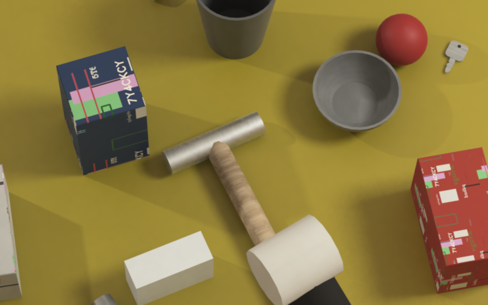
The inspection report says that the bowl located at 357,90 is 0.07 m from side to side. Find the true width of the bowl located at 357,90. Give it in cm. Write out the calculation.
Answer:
Physical span = 7.0 cm (from the question)
There's nothing to calculate: the width is 7.0 cm.
